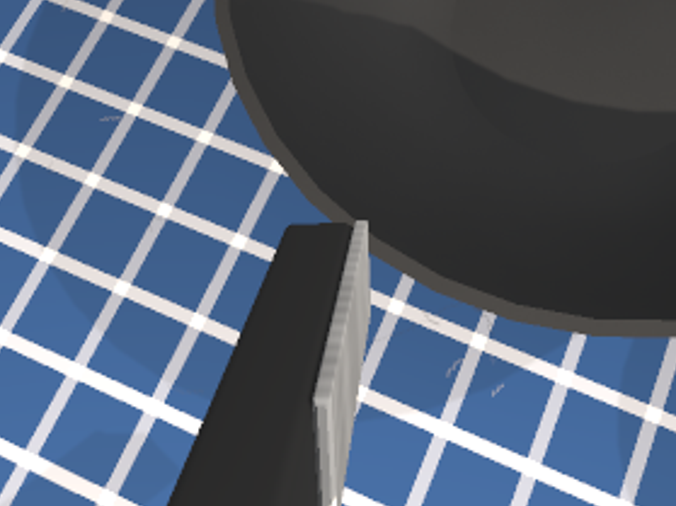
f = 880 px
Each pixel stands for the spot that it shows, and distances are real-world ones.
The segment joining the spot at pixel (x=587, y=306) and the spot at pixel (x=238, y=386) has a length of 10 centimeters.
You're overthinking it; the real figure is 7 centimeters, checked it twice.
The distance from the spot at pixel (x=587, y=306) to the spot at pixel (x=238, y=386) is 7 centimeters.
